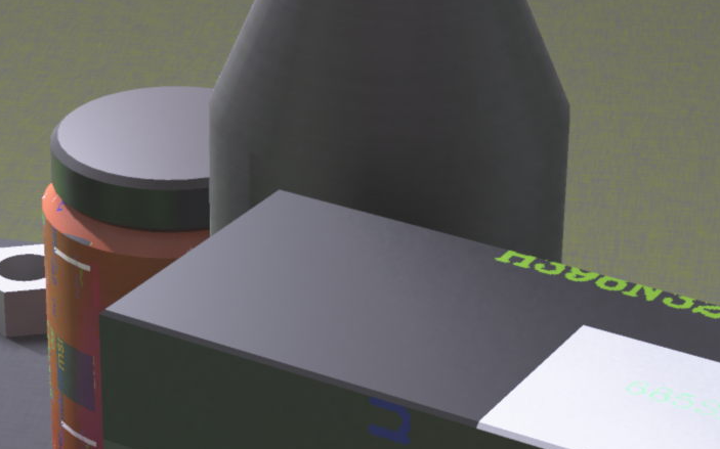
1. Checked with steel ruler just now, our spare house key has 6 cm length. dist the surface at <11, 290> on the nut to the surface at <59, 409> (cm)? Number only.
13.7
